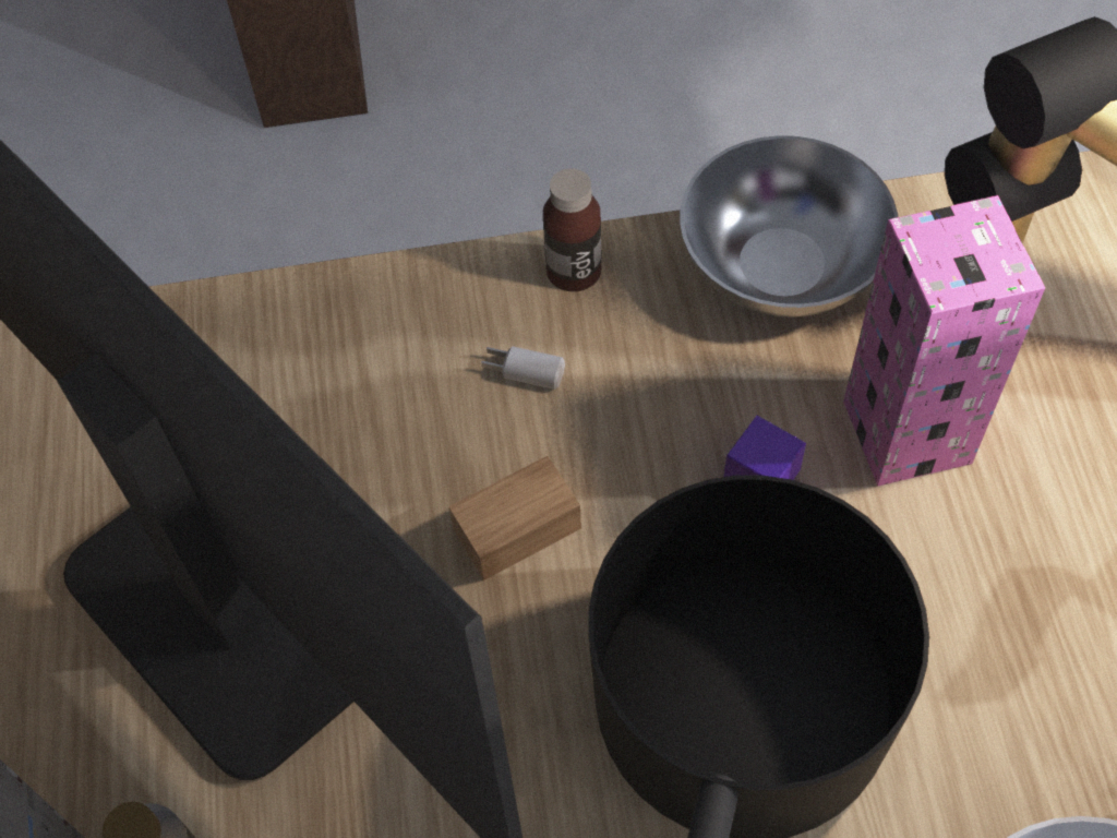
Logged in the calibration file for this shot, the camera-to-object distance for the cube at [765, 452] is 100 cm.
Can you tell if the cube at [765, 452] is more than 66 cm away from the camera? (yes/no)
Yes
